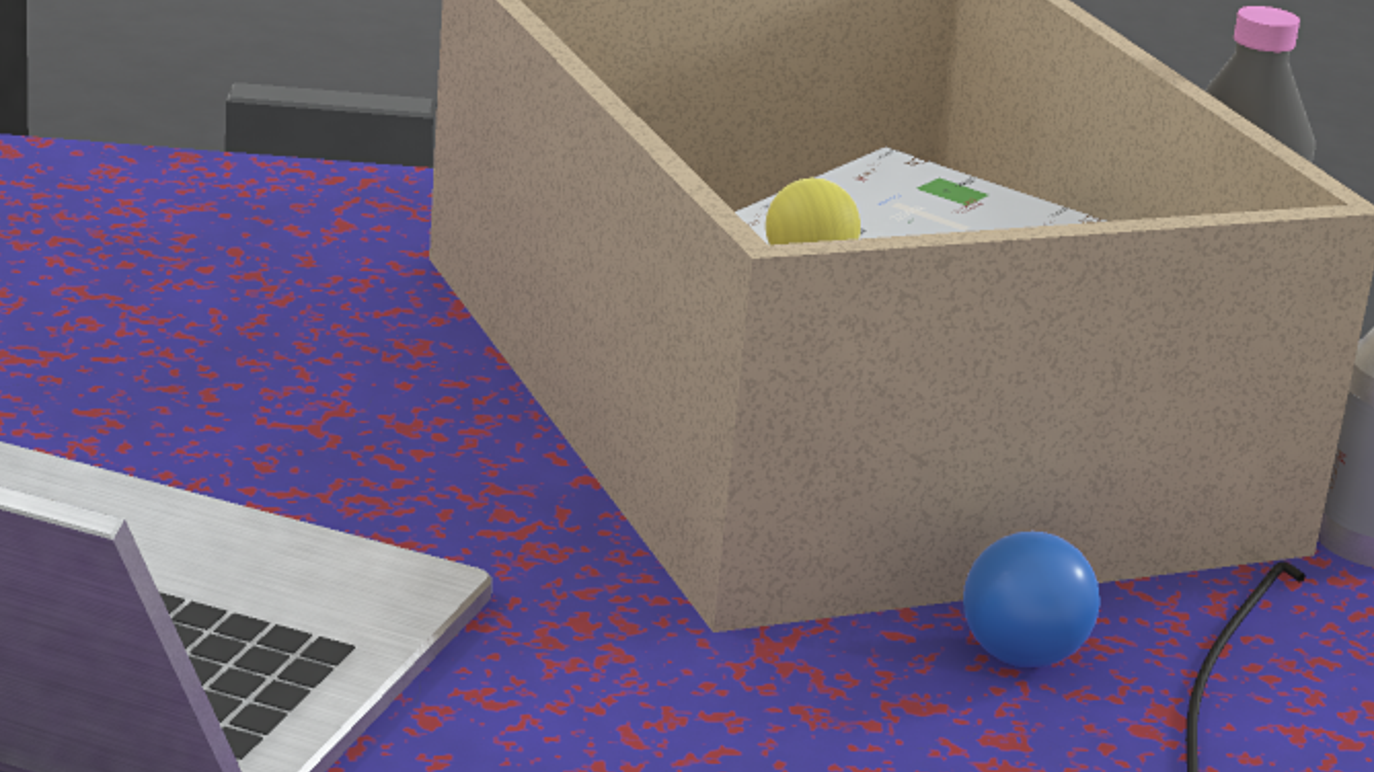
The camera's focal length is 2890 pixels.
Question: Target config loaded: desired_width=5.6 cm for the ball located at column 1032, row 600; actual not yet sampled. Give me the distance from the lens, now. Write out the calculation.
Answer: Physical span ≈ 5.5 cm
Endpoints: (964, 599), (1097, 599)
Span in the image = 1097 − 964 = 133 px
Depth = focal length × physical span ÷ span in the image = 2890 × 5.5 ÷ 133 = 119.5 cm
